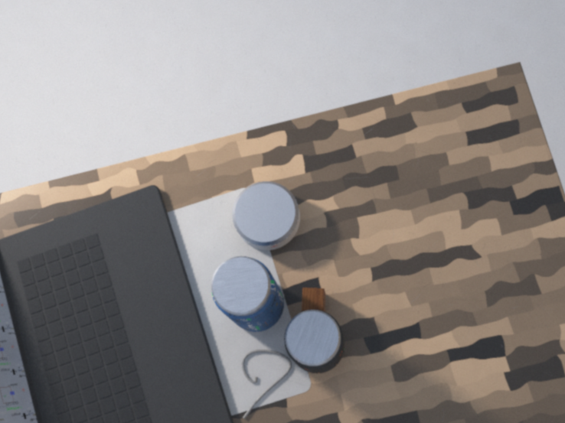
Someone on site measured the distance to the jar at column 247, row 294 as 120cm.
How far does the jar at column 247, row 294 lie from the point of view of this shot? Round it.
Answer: 120cm
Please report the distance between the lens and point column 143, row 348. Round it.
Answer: 137cm
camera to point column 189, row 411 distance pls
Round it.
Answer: 134cm
